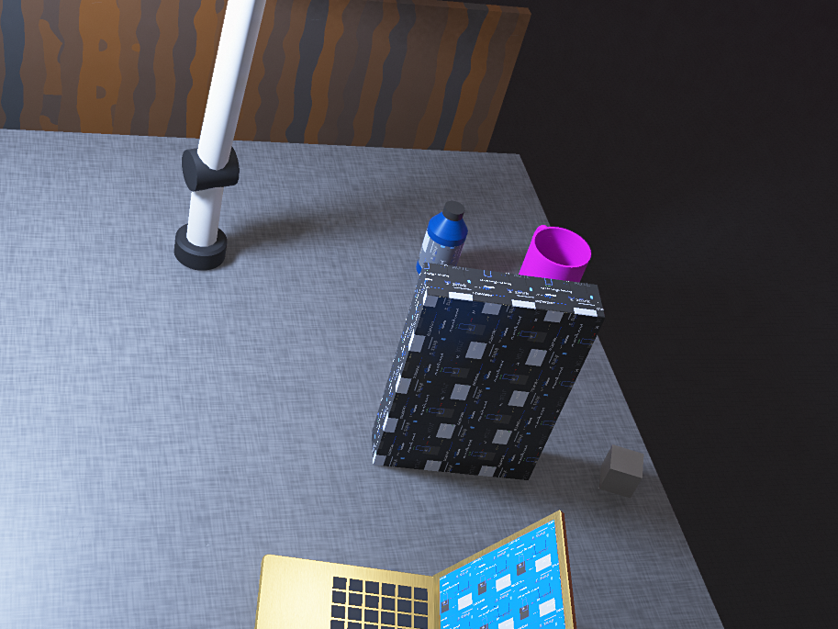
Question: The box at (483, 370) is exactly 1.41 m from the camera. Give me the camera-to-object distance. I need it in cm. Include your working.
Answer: Depth = 141.0 cm (your figure)
Answer: 141.0 cm
